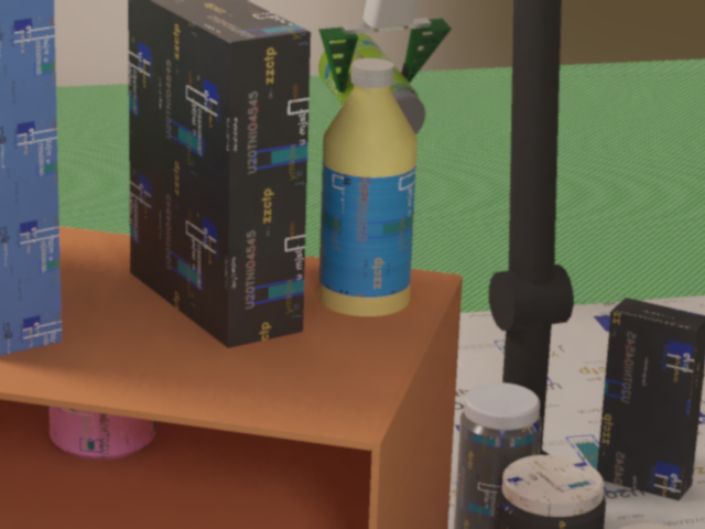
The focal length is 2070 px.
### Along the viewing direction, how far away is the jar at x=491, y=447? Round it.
approx. 1.7 m

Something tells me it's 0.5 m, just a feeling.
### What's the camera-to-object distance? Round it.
approx. 1.7 m

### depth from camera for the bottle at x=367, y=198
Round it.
approx. 1.5 m

